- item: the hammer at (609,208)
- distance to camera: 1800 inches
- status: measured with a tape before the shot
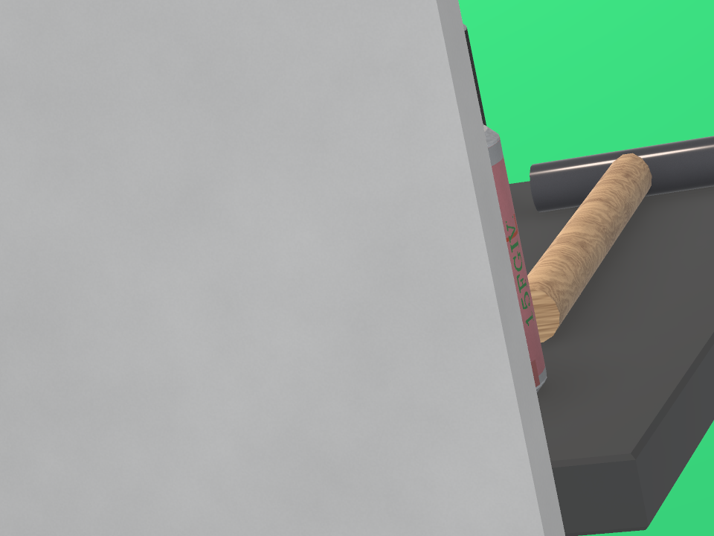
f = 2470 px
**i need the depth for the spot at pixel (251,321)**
30.4 inches

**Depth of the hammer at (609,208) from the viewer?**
It looks closer to 48.5 inches, so I'd double-check that 1800 inches.

